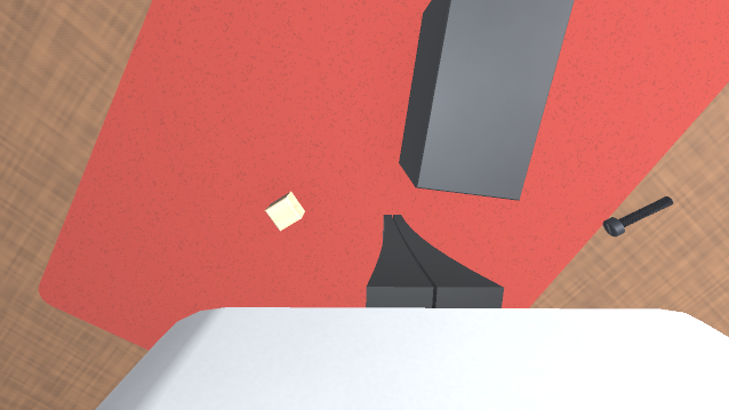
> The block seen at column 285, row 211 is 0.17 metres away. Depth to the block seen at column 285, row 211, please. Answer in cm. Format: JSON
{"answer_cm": 17}
